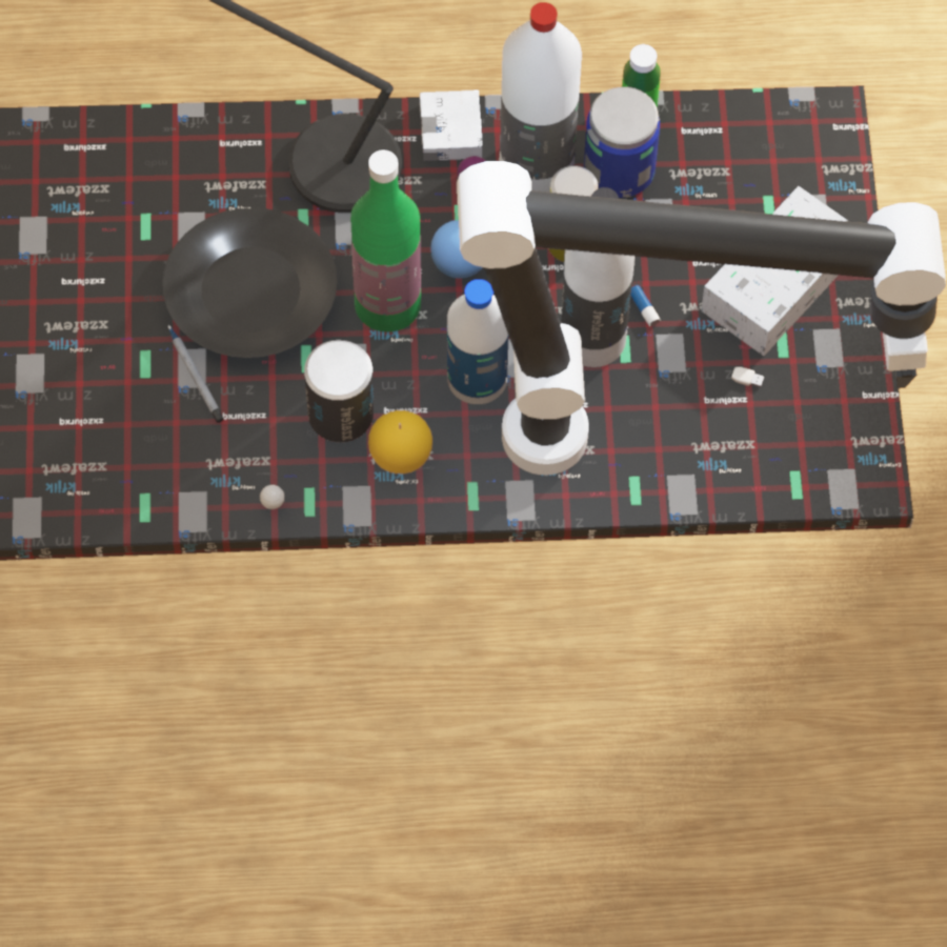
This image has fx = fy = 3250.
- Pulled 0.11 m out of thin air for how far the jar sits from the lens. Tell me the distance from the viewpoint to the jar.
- approximately 3.7 m
